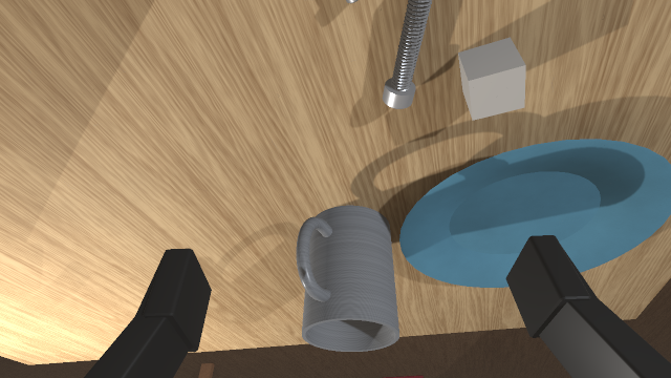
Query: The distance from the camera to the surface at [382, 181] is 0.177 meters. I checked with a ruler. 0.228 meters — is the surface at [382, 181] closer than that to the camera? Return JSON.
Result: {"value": true}
